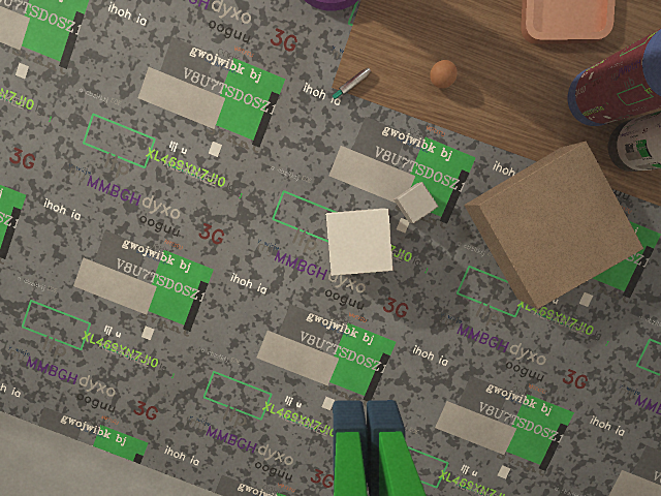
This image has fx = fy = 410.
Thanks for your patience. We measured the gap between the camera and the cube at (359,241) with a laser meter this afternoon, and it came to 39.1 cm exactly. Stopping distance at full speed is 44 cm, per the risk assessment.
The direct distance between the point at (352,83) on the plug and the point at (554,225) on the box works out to 24.4 cm.
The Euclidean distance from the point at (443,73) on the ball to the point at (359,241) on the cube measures 18.5 cm.
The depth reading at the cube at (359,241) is 39.1 cm.
